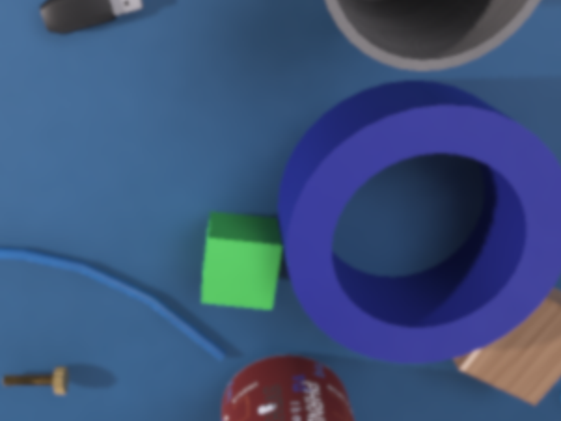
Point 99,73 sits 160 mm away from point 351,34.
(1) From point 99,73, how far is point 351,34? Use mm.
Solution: No need to estimate: it's 160 mm.
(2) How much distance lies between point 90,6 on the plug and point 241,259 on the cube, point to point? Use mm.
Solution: It comes to 148 mm.
